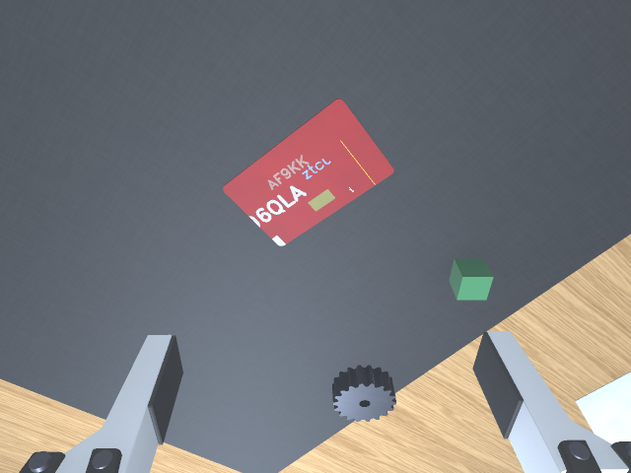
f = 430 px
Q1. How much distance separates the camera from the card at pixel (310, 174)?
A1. 24.4 cm

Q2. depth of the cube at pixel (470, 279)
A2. 26.5 cm

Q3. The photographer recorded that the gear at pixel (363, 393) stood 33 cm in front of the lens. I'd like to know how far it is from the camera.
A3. 33 cm

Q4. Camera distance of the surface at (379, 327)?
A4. 31.5 cm

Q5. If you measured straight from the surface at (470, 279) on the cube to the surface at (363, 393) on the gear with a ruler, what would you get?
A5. 12.9 cm

